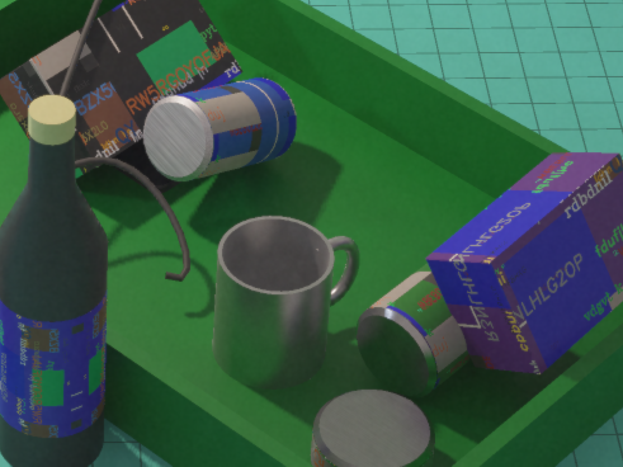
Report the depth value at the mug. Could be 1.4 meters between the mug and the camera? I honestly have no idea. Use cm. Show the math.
Real span ≈ 8.5 cm
Opposite edges: (215, 283), (327, 321)
Span in the image = sqrt((327 - 215)^2 + (321 - 283)^2) = 118 px
Focal length ≈ 2690 px
Depth = focal length * real span / span in the image = 2690 * 8.5 / 118 = 193.8 cm
